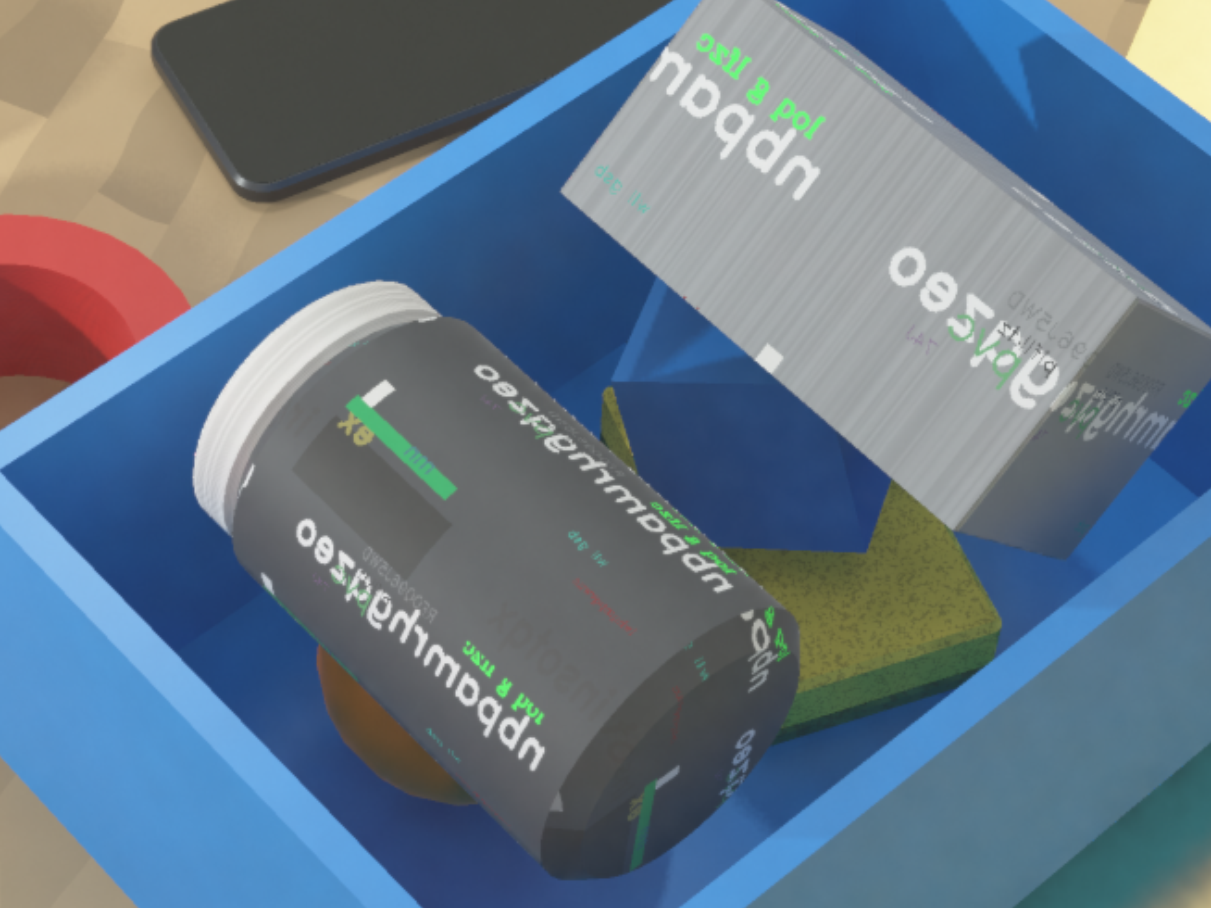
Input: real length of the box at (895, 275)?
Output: 0.147 meters, roughly.
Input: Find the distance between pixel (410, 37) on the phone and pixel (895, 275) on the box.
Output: It comes to 0.284 meters.
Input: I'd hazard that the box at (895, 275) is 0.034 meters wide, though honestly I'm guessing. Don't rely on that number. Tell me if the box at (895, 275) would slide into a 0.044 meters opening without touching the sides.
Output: no
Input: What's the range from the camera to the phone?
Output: Maybe 1.022 meters.
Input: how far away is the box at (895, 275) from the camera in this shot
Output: Maybe 0.77 meters.
